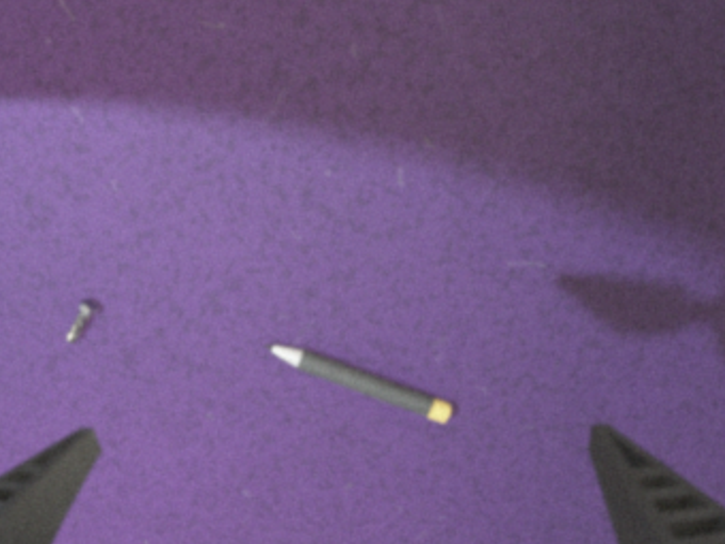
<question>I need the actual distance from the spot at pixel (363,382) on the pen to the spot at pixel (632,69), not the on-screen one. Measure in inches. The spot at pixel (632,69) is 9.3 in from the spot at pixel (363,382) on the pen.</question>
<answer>It comes to 9.3 in.</answer>
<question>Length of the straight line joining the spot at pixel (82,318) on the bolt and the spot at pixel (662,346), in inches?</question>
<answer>It comes to 14.7 in.</answer>
